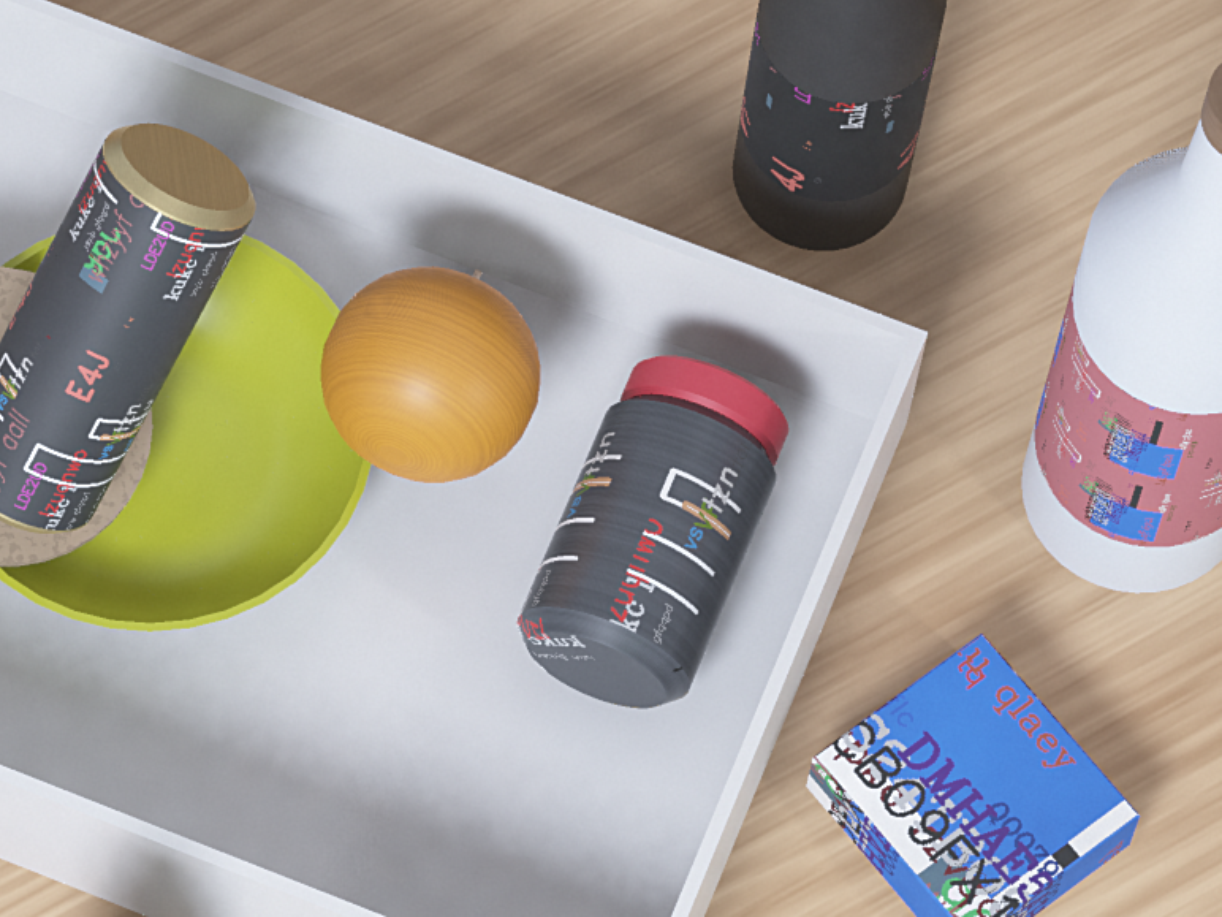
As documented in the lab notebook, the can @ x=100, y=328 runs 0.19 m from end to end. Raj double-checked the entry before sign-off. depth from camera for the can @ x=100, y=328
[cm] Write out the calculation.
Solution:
Real size: about 19.0 cm, as given
Opposite edges: (1, 519), (199, 138)
Size in pixels = sqrt((199 - 1)^2 + (519 - 138)^2) = 429 px
Focal length: about 7180 px
Distance = focal length * real size / size in pixels = 7180 * 19.0 / 429 = 318.0 cm
